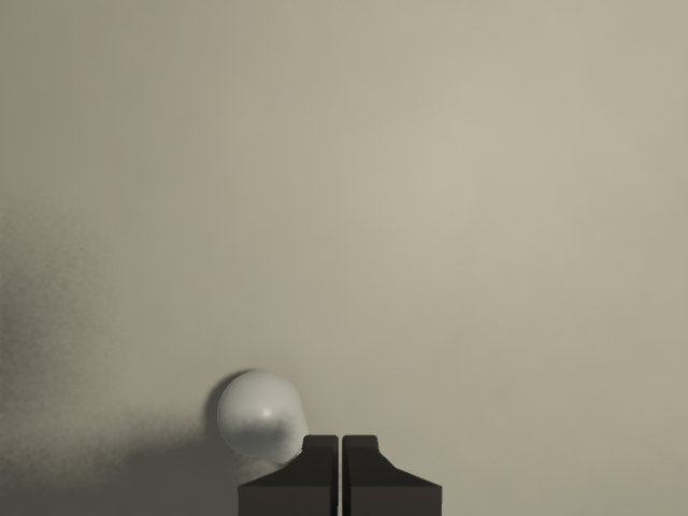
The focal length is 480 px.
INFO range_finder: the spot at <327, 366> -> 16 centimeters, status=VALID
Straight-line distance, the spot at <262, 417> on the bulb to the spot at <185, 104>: 9.7 centimeters.
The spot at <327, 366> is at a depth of 16 centimeters.
